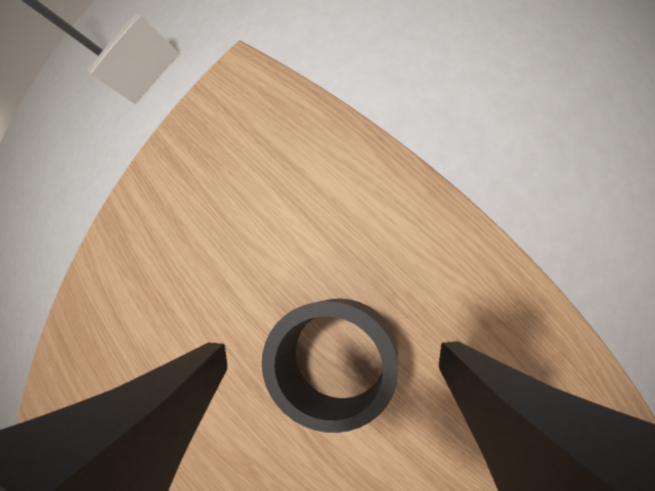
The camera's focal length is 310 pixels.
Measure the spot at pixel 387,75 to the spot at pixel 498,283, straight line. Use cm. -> 117.7 centimeters
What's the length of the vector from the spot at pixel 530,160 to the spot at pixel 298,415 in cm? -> 118.9 centimeters
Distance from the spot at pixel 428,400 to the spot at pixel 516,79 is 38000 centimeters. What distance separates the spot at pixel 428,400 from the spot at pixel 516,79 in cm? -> It looks closer to 134.9 centimeters, so I'd double-check that 38000 centimeters.
